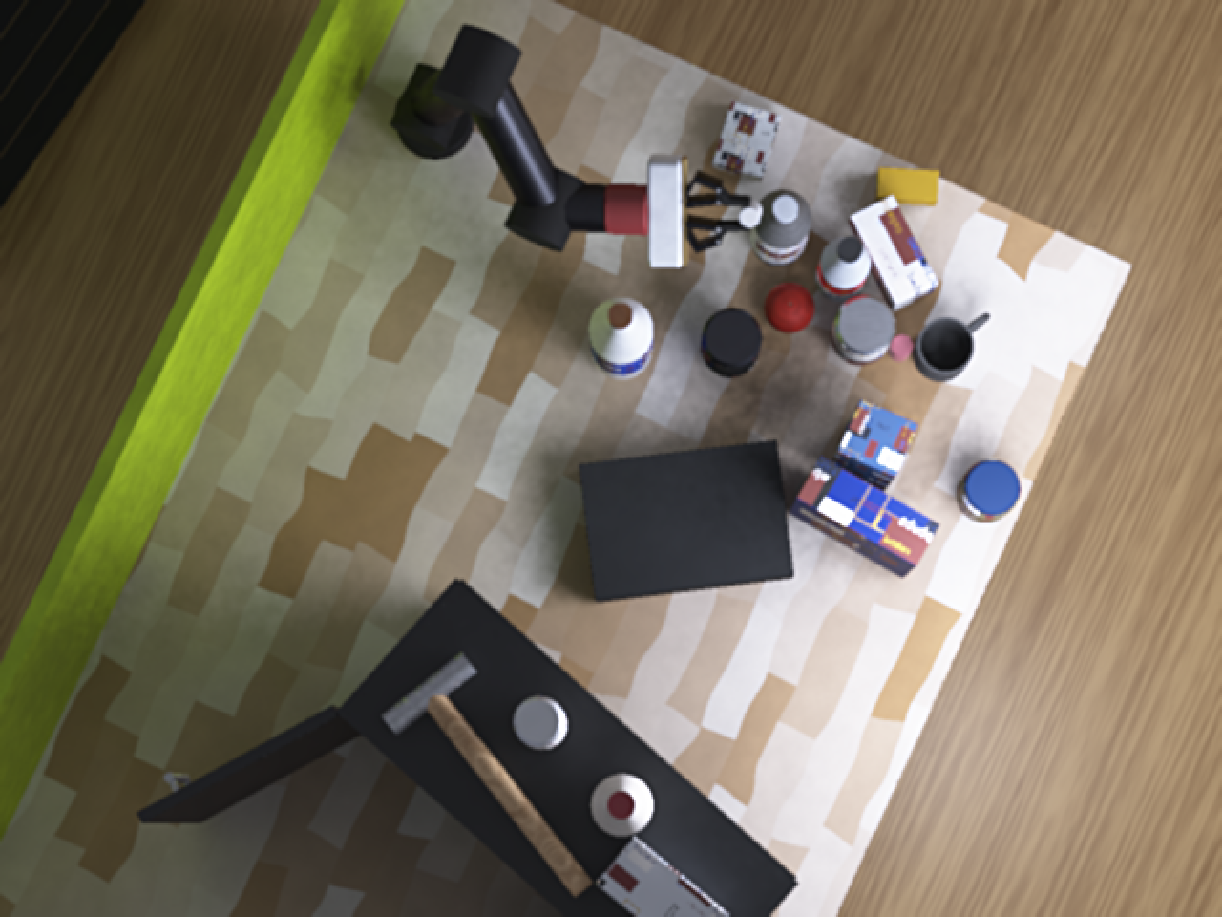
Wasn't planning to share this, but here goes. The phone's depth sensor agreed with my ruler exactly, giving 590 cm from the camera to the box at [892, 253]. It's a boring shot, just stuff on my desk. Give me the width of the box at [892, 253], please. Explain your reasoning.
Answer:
Distance from the camera = 590.0 cm, as given
Opposite edges: (871, 264), (915, 241)
Size in pixels = sqrt((915 - 871)^2 + (264 - 241)^2) = 50 px
Focal length: about 3490 px
True size = distance from the camera * size in pixels / focal length = 590.0 * 50 / 3490 = 8.5 cm
